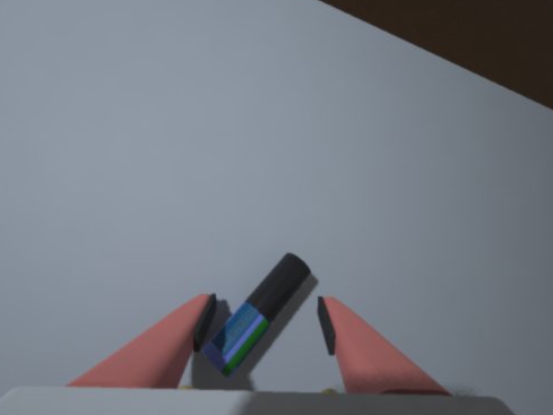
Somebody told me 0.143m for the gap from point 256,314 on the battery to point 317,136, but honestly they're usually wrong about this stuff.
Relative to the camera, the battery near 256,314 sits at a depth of 0.133m.
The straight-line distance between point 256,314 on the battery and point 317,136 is 0.126m.
